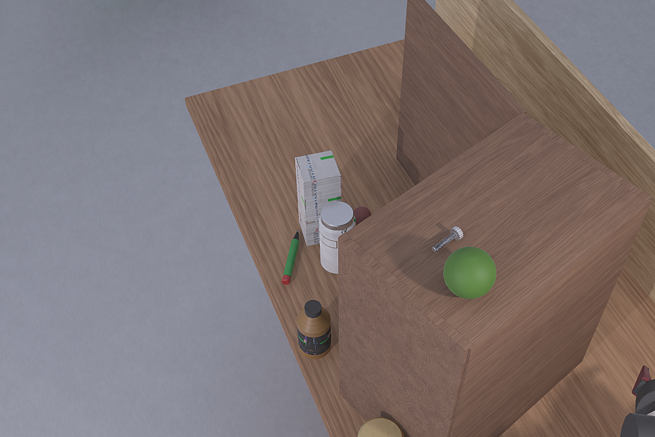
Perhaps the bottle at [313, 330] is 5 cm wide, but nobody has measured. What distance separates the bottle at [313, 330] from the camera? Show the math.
True size ≈ 5.9 cm
Endpoints: (297, 329), (330, 329)
Size in pixels = 330 − 297 = 33 px
Focal length ≈ 810 px
Distance = focal length × true size / size in pixels = 810 × 5.9 / 33 = 144.8 cm
